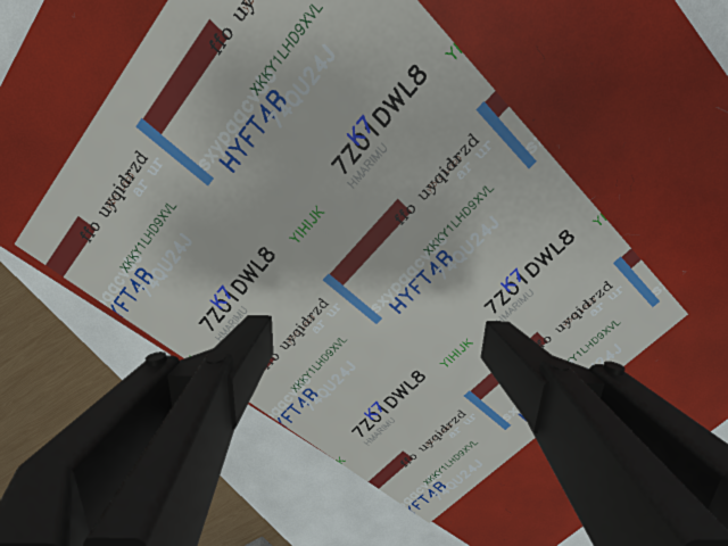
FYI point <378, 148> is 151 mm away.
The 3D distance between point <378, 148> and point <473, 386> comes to 146 mm.
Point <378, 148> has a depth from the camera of 151 mm.
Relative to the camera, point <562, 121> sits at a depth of 151 mm.
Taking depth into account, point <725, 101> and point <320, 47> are 193 mm apart.
